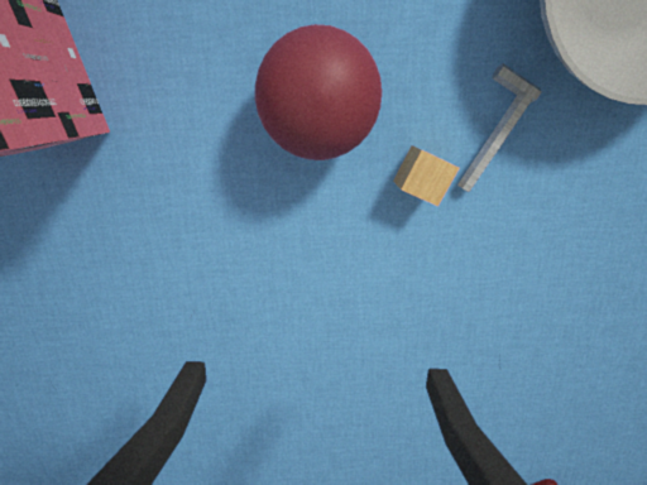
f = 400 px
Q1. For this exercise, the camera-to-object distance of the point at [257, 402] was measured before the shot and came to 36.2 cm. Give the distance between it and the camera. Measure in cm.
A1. 36.2 cm

